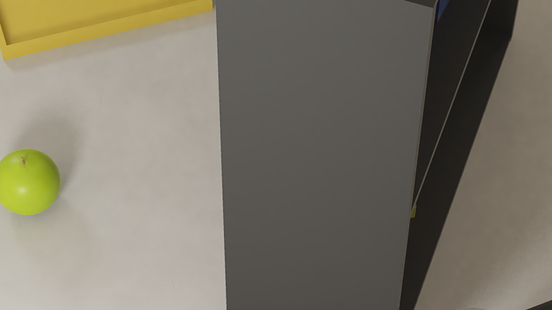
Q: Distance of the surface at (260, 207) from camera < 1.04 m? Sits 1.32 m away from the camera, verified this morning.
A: nope
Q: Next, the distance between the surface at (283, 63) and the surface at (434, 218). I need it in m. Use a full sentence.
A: The segment joining the surface at (283, 63) and the surface at (434, 218) has a length of 0.43 m.
